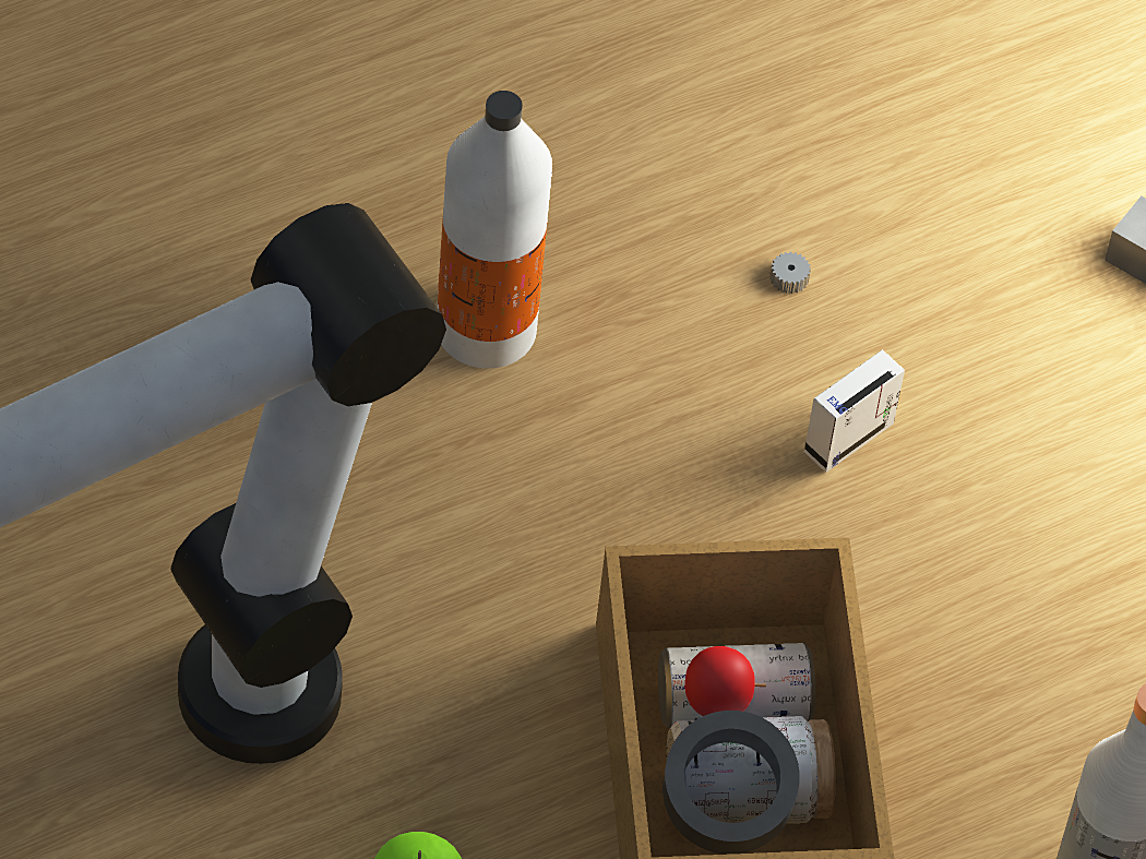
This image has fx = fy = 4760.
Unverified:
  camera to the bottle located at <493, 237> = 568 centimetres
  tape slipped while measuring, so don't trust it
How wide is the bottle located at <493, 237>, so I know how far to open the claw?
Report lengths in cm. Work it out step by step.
Depth: about 397.9 cm
Edge pixels: (442, 225), (544, 233)
Size in pixels = sqrt((544 - 442)^2 + (233 - 225)^2) = 102 px
Physical size = depth * size in pixels / focal length = 397.9 * 102 / 4760 = 8.5 cm
